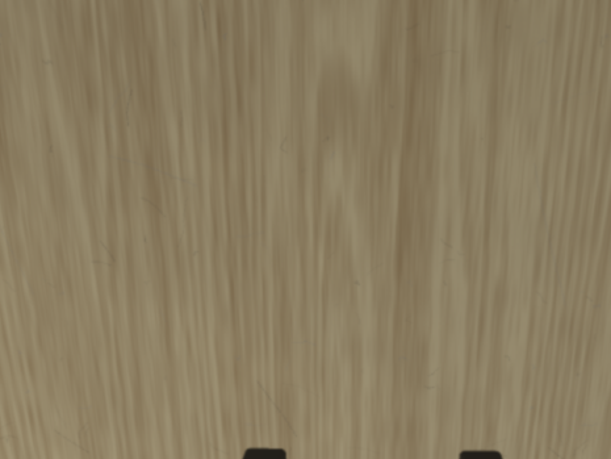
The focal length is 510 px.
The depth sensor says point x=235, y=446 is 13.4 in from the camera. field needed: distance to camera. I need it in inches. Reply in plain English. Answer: Using the given value, 13.4 in.
